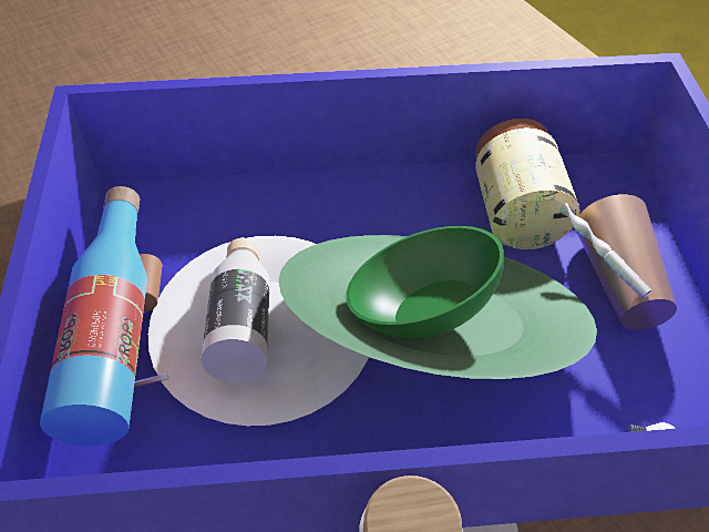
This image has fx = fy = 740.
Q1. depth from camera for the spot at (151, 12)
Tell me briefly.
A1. Depth: 97.9 centimeters.

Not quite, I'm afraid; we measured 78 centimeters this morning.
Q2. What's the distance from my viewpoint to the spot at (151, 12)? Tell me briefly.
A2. Depth: 78 centimeters.

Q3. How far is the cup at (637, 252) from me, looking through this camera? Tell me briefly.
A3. 51.2 centimeters.

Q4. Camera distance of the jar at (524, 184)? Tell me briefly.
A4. 53.3 centimeters.

